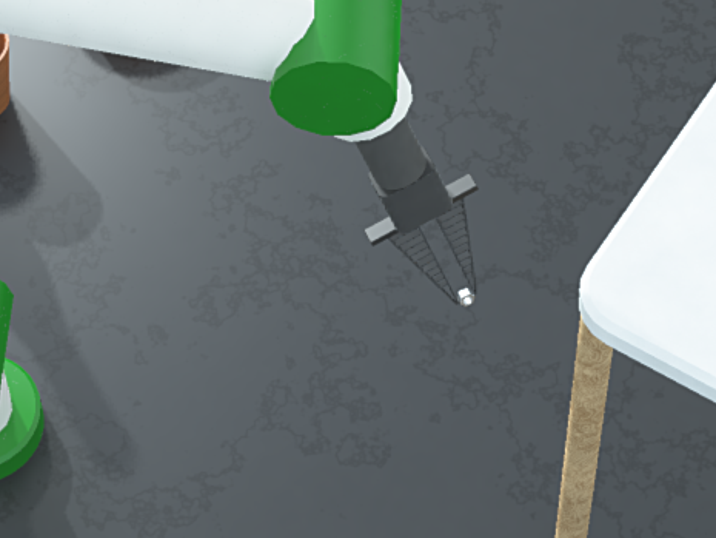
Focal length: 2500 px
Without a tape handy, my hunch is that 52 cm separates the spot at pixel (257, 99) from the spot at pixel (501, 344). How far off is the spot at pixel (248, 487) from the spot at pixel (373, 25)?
61 cm
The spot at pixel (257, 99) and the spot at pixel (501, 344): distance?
38 cm
